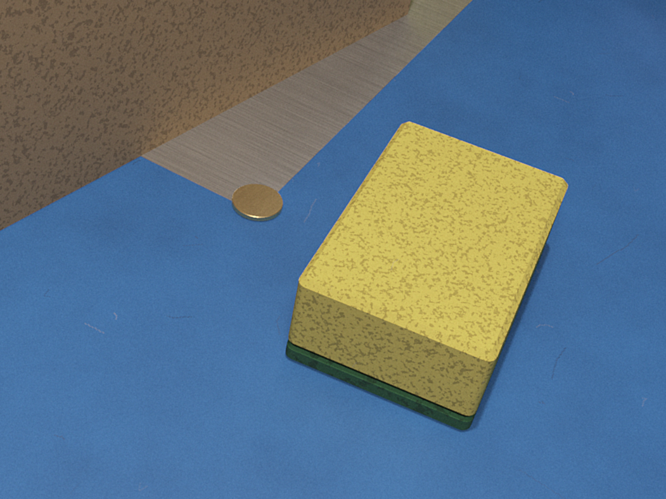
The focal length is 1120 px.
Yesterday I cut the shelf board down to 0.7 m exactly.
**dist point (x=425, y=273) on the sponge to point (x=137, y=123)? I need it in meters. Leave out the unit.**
0.13

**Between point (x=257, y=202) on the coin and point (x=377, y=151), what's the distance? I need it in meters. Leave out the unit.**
0.06

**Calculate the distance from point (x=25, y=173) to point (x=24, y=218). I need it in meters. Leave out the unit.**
0.02

